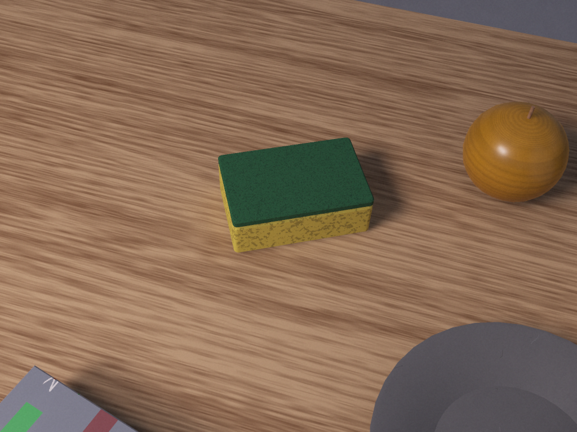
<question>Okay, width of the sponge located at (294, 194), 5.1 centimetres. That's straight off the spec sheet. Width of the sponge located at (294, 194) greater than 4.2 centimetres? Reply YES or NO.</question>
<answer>YES</answer>
